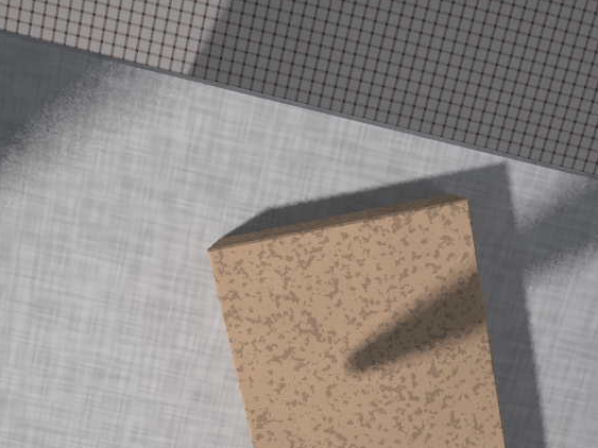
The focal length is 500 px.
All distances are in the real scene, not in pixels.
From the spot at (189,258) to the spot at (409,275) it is 3.4 inches.
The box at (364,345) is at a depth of 7 inches.
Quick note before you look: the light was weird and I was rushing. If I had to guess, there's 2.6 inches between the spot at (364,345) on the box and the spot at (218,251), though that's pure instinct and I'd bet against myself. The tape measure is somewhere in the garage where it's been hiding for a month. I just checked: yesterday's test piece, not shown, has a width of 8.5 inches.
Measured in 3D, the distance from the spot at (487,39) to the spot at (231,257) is 38.2 inches.
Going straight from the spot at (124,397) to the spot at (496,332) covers 6.2 inches.
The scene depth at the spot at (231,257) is 6.9 inches.
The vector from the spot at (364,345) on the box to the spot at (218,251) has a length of 2.5 inches.
